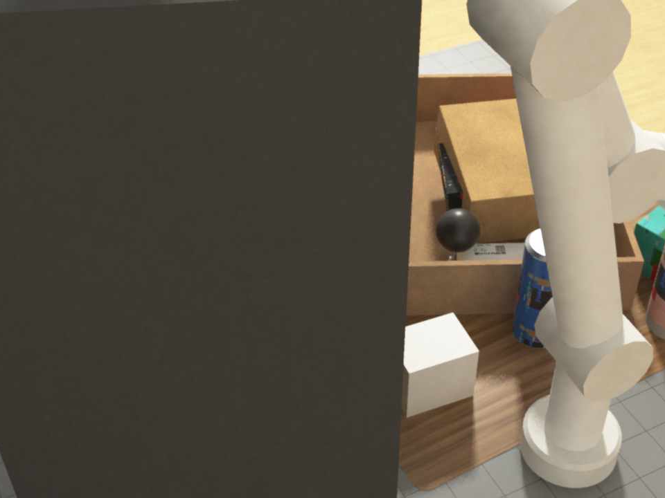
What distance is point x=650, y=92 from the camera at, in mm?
2640 millimetres
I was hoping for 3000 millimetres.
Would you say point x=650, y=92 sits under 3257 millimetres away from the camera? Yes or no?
yes
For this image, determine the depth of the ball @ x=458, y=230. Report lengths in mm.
1100 millimetres
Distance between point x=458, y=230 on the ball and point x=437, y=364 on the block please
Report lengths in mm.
179 millimetres
